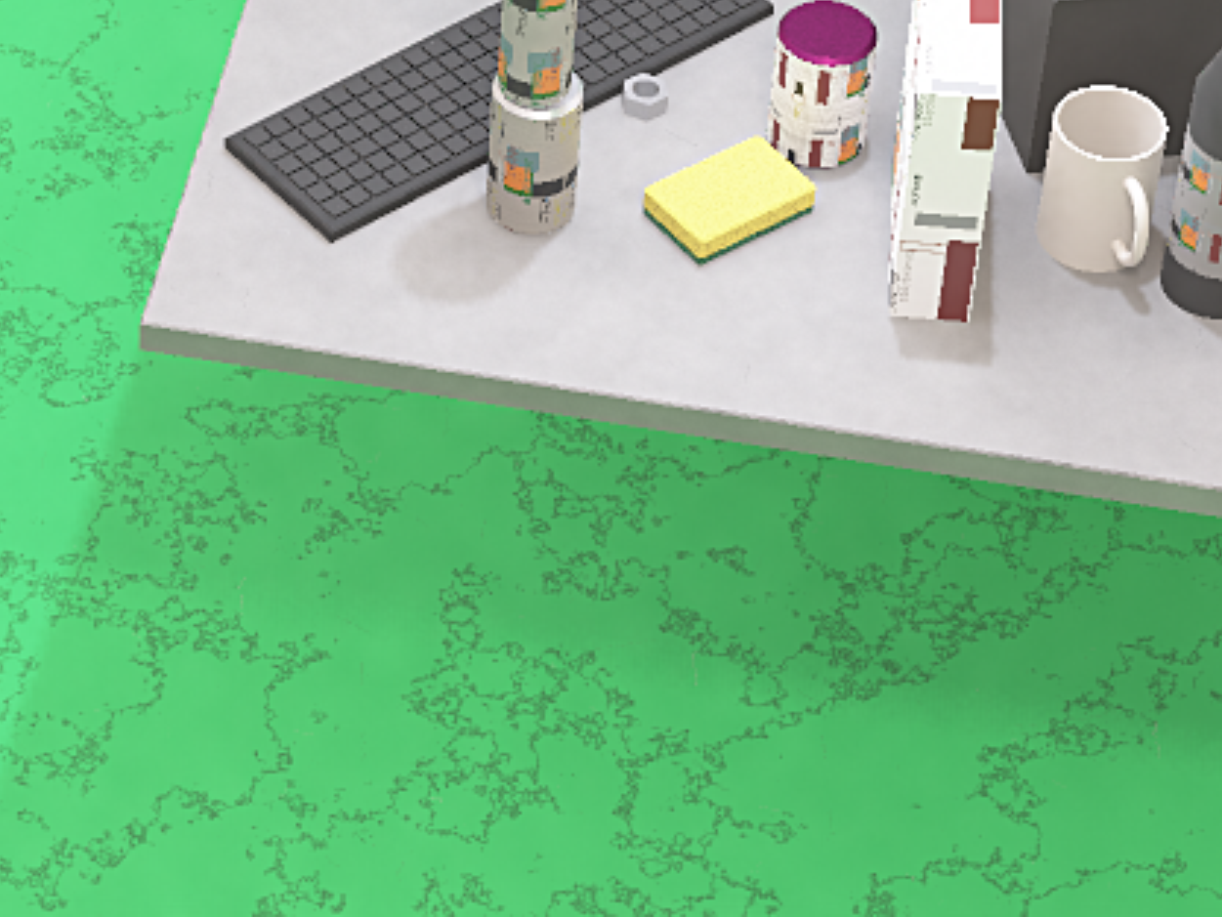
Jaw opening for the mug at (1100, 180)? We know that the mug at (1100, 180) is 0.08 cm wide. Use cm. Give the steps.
0.08 cm can't be right, so I'll go by the picture.
Distance ≈ 362.7 cm
Edges: (1047, 170), (1154, 188)
Size in the image = √((1154 − 1047)² + (188 − 170)²) = 109 px
Focal length ≈ 4990 px
Physical size = distance × size in the image ÷ focal length = 362.7 × 109 ÷ 4990 = 7.9 cm
